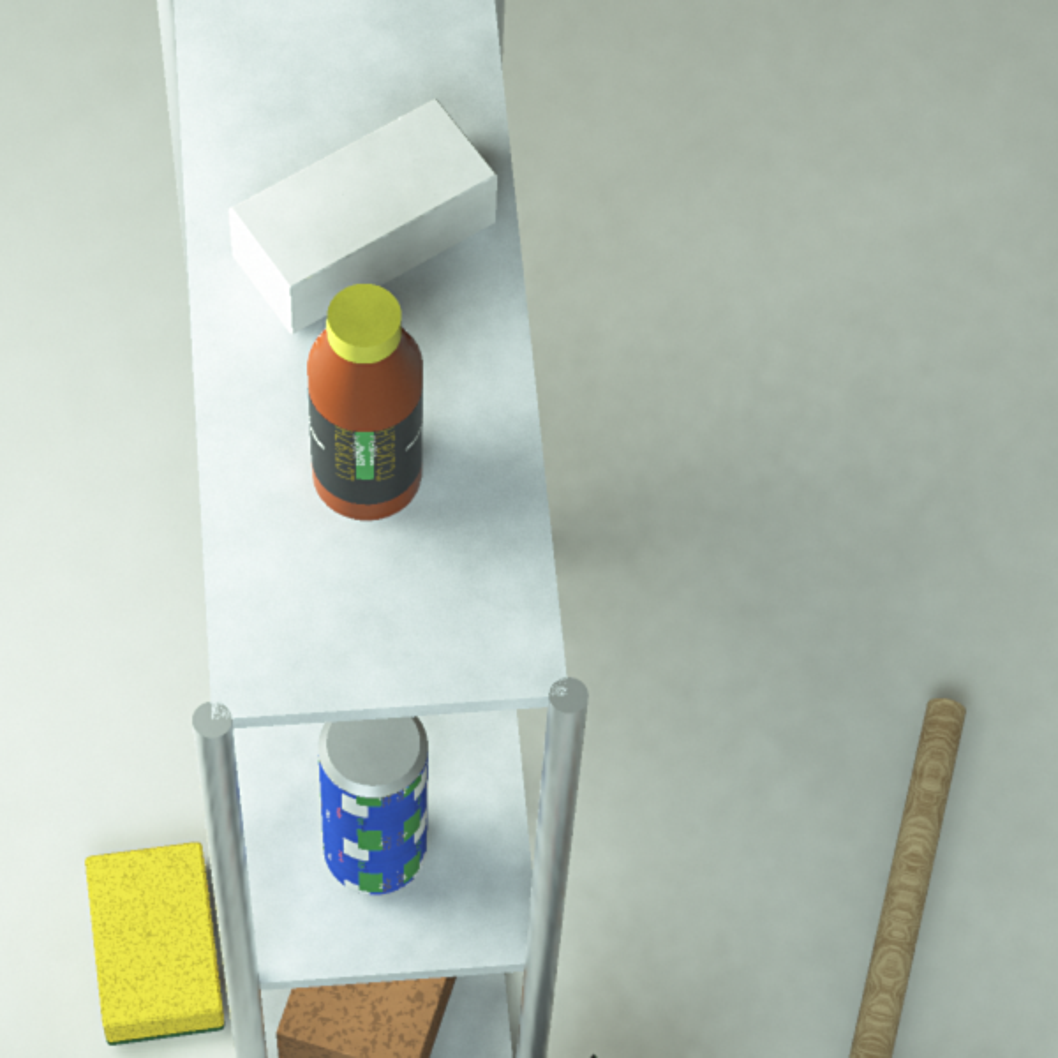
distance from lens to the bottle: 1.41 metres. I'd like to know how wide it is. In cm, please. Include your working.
Distance from the camera = 141.0 cm (as stated)
Edge pixels: (309, 402), (422, 402)
Size in pixels = 422 - 309 = 113 px
Focal length ≈ 3420 px
Physical size = distance from the camera * size in pixels / focal length = 141.0 * 113 / 3420 = 4.7 cm
